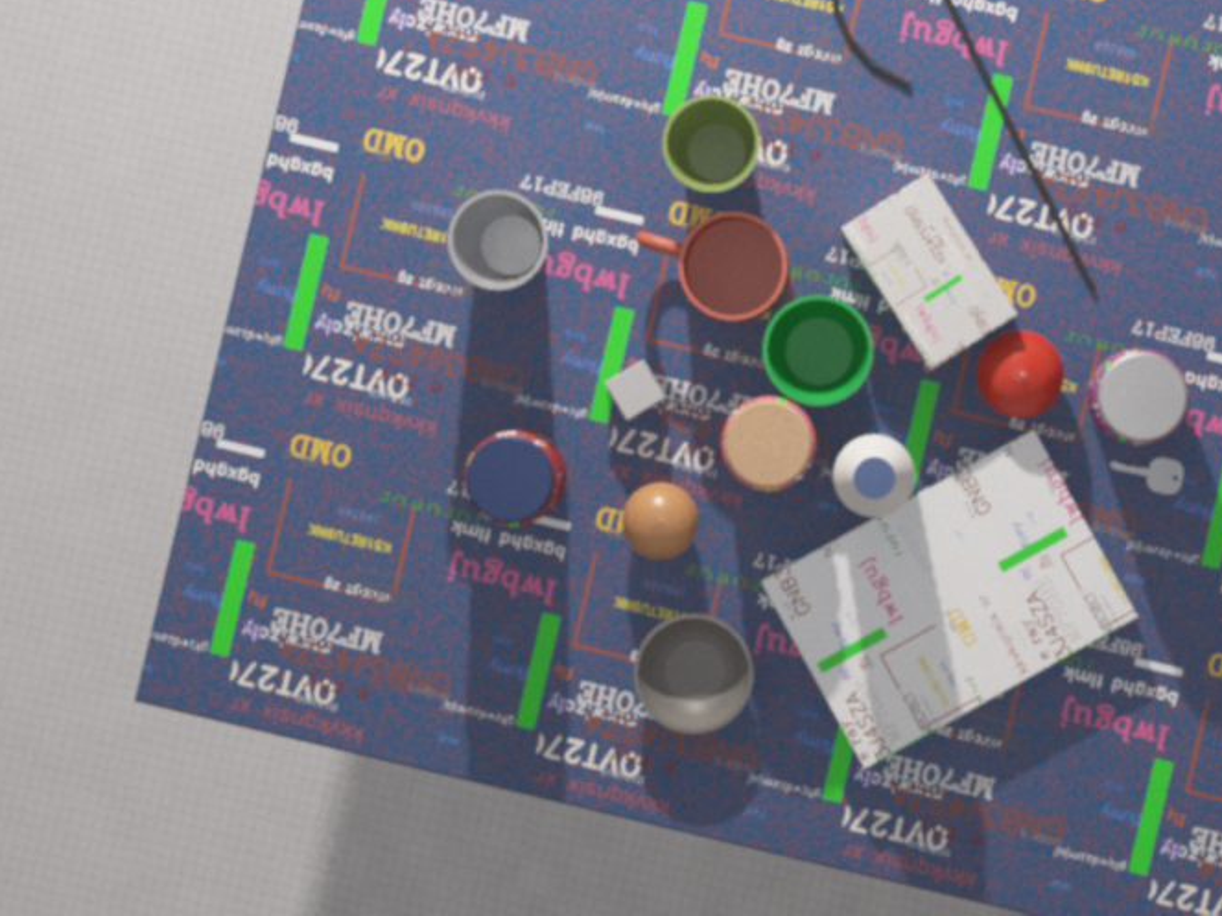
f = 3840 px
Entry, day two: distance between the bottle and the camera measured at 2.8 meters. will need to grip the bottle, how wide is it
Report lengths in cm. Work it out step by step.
Distance from the camera ≈ 280.0 cm (given)
Edges: (834, 474), (913, 474)
Size in the image = 913 − 834 = 79 px
Real size = distance from the camera × size in the image / focal length = 280.0 × 79 / 3840 = 5.8 cm
